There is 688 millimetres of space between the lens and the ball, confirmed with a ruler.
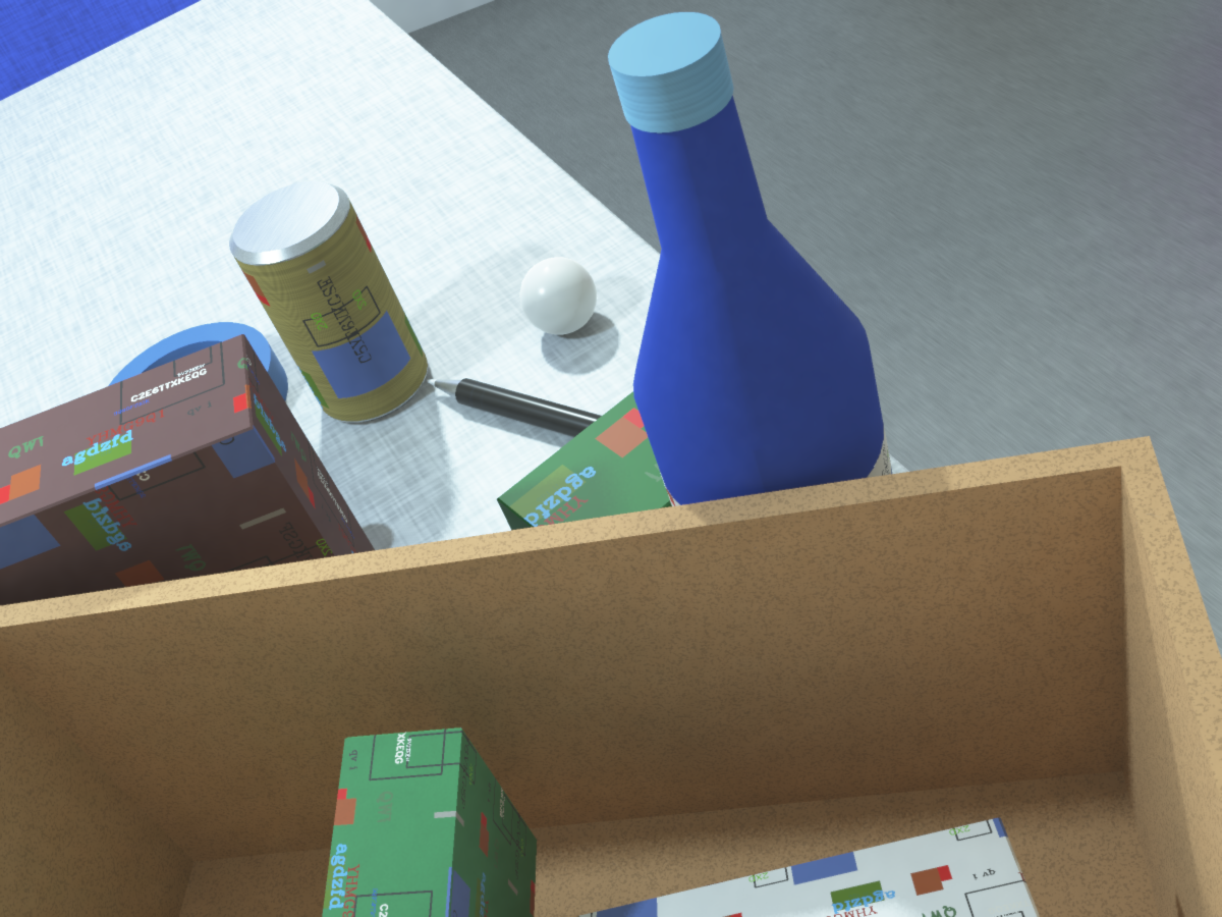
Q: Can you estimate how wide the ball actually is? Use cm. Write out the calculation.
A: Distance: about 68.8 cm, as given
Edge pixels: (520, 295), (596, 295)
Apparent span = 596 - 520 = 76 px
Focal length: about 1360 px
Physical span = distance * apparent span / focal length = 68.8 * 76 / 1360 = 3.8 cm
